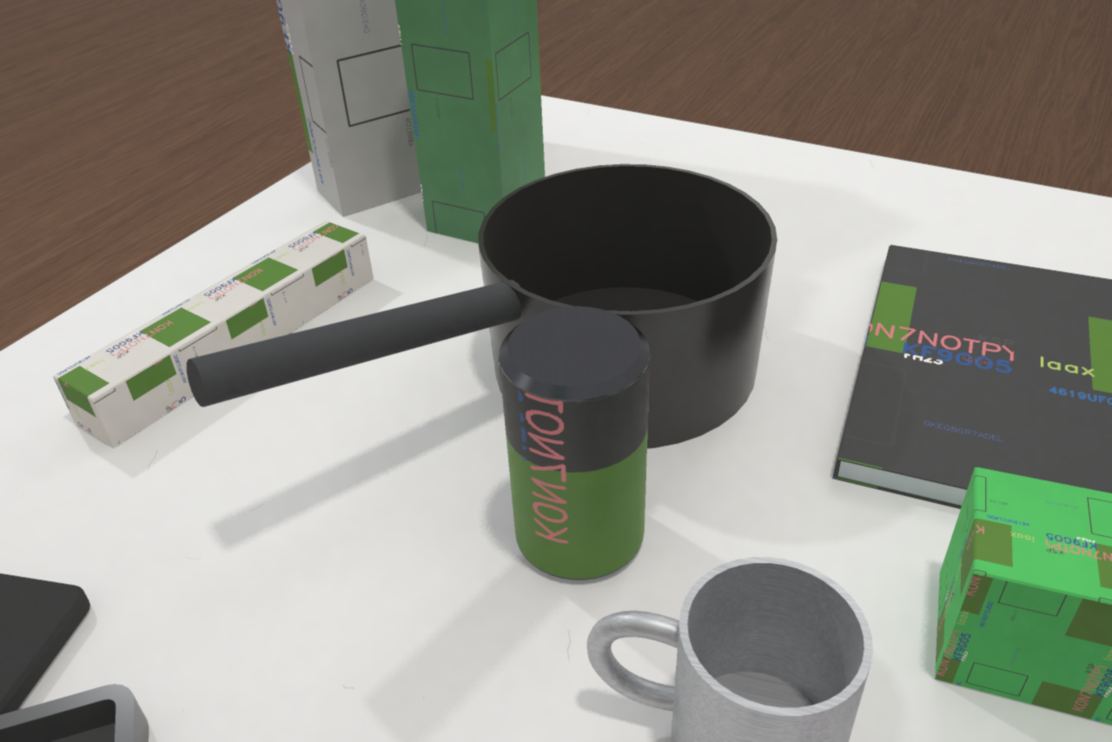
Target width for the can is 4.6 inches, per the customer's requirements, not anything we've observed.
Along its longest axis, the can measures 5.2 inches.
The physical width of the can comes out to 2.5 inches.
